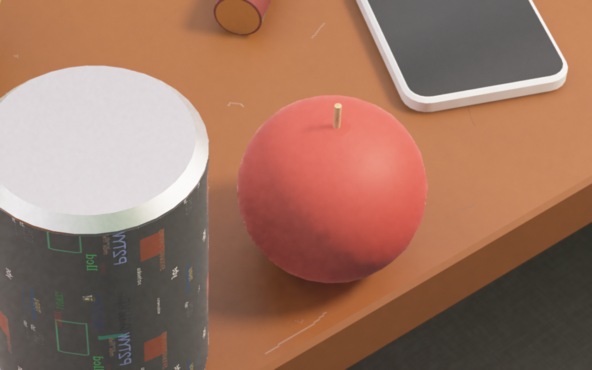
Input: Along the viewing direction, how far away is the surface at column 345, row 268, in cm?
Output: Approximately 65.2 centimeters
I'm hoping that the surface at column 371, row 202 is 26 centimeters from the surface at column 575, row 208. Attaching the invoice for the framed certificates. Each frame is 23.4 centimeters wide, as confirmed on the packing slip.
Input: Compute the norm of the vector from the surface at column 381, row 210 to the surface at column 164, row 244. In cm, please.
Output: Approximately 10.2 centimeters
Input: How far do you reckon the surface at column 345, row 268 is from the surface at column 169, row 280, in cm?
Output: Approximately 8.9 centimeters
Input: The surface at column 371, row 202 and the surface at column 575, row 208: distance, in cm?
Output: Approximately 12.3 centimeters
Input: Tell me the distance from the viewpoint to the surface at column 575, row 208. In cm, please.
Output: Approximately 73 centimeters
